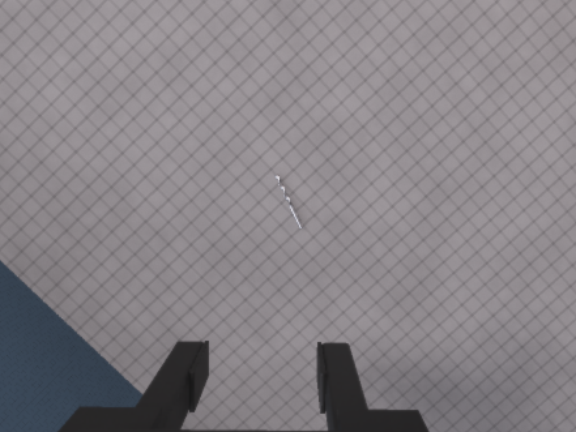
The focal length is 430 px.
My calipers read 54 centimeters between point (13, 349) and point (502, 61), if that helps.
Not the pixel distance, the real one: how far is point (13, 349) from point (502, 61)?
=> 54 centimeters.
